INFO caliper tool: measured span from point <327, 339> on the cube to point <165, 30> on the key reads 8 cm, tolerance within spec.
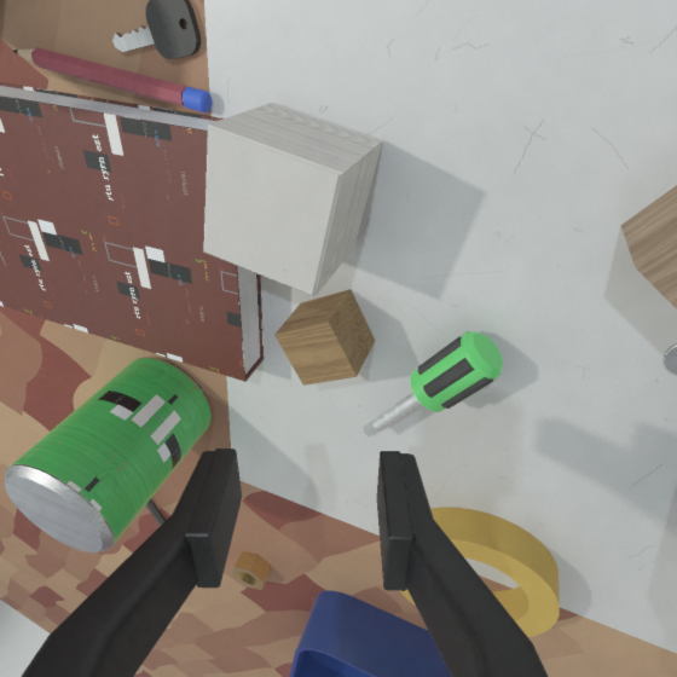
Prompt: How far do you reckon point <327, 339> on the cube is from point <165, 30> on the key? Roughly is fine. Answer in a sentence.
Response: It's 8 cm.

